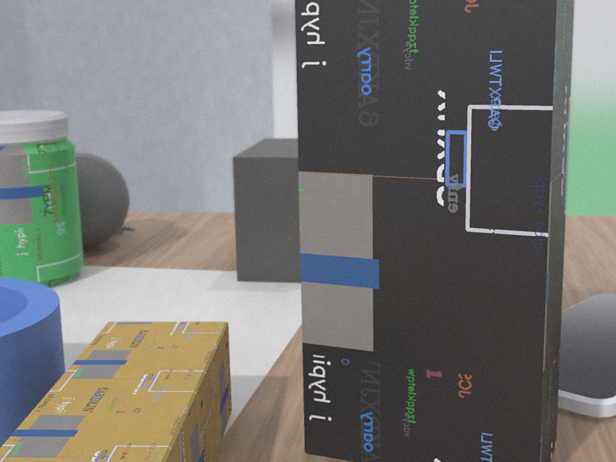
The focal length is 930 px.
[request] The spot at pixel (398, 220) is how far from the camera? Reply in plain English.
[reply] I'd say 301 mm.
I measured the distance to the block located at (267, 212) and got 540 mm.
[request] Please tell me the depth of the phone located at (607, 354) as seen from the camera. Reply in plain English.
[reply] The camera is 397 mm from the phone located at (607, 354).
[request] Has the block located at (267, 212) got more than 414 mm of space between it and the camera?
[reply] yes
